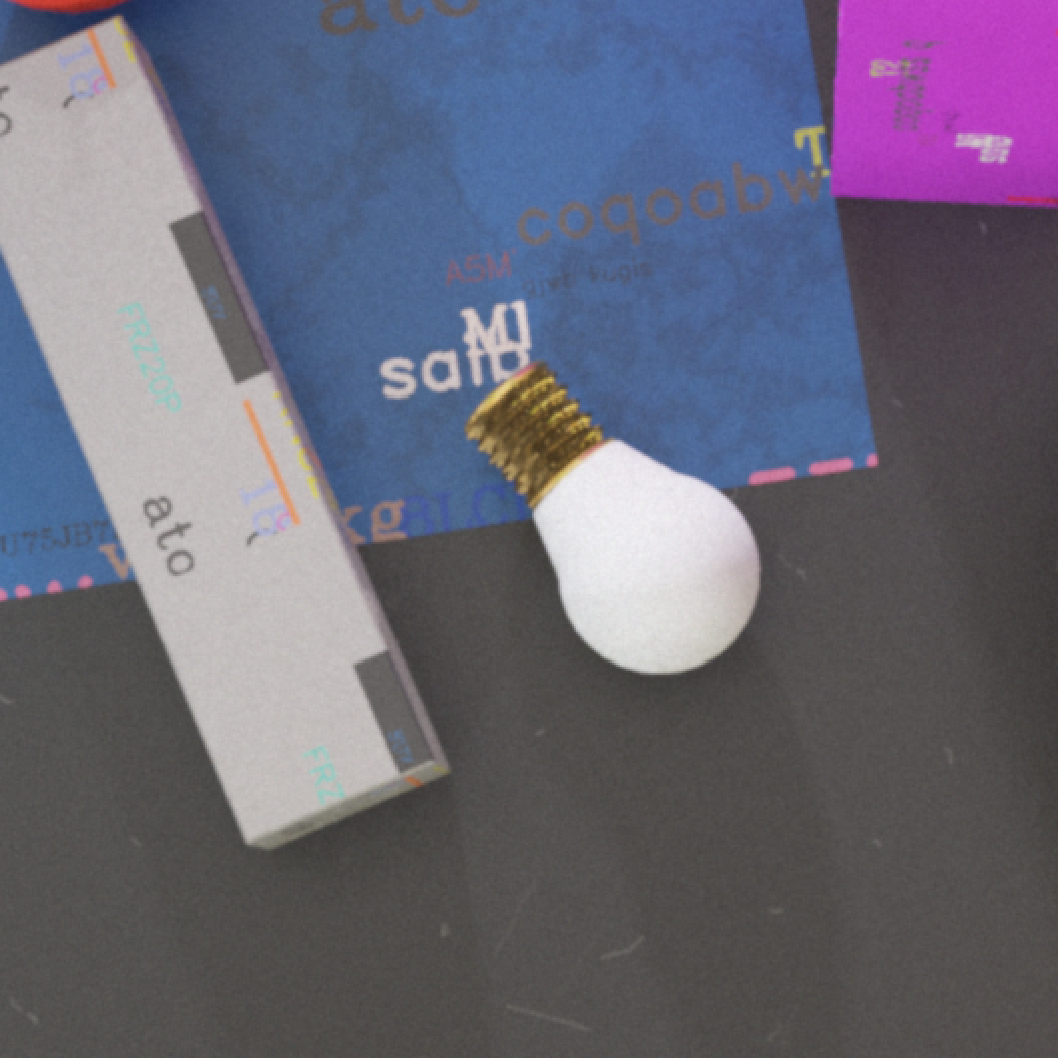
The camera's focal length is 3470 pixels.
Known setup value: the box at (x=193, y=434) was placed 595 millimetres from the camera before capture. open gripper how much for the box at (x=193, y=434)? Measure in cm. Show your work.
Depth = 59.5 cm (given)
Edges: (95, 474), (289, 392)
Span in pixels = sqrt((289 - 95)^2 + (474 - 392)^2) = 211 px
Actual span = depth * span in pixels / focal length = 59.5 * 211 / 3470 = 3.6 cm
